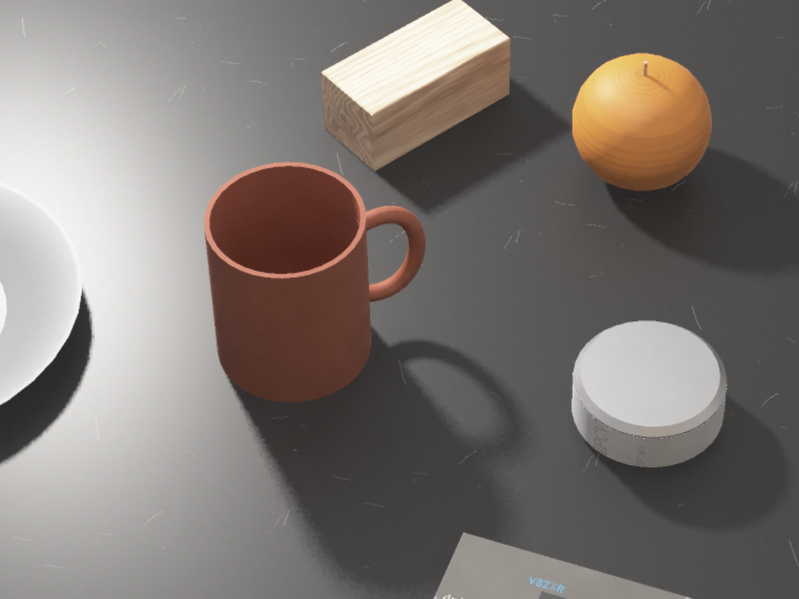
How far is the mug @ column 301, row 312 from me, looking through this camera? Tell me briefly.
That's 1.39 m.
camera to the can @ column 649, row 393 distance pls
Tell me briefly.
Maybe 1.4 m.
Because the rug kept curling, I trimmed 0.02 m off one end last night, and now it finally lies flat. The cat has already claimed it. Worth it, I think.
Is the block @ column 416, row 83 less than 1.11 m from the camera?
No.
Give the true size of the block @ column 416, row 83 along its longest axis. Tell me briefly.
My estimate is 0.12 m.
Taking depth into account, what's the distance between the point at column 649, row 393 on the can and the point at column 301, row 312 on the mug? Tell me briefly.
I get 0.2 m.
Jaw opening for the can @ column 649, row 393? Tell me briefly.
Close to 0.08 m.
